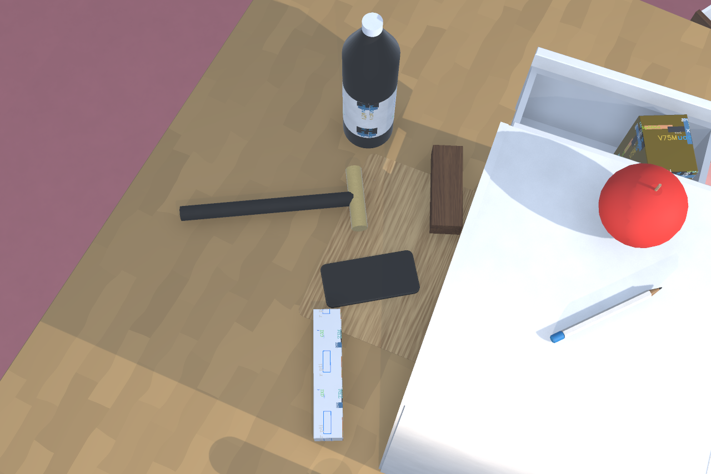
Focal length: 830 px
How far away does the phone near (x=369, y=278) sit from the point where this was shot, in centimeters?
The camera is 136.2 cm from the phone near (x=369, y=278).
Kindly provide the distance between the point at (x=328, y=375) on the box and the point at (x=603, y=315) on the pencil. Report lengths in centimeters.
Somewhere around 62.5 cm.
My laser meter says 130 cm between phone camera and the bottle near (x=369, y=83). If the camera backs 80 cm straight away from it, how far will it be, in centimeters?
Going by the figure you gave, it's 210 cm.
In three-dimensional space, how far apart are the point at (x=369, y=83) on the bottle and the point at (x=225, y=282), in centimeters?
Straight line: 41.7 cm.
